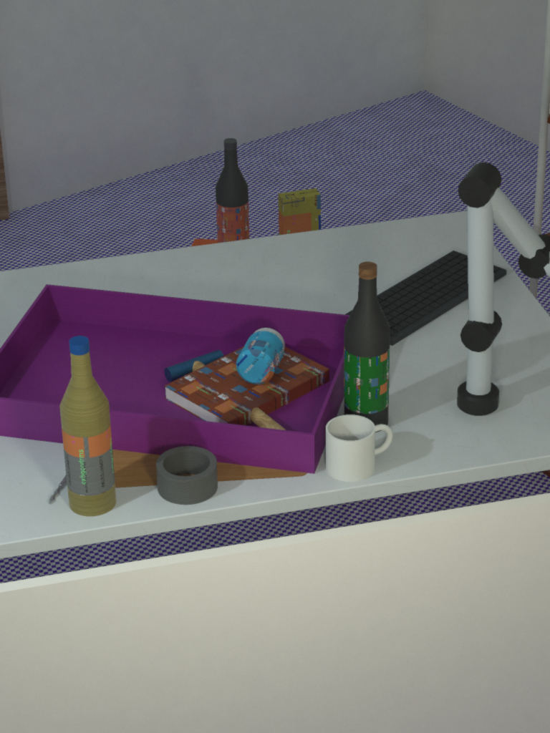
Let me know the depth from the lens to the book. 310 cm
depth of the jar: 309 cm
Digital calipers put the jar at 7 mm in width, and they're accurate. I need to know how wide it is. About 7 cm, going by the photo. Is 7 mm a typo?
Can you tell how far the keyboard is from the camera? 343 cm
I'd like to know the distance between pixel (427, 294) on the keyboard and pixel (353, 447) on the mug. 62 cm
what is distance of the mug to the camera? 289 cm
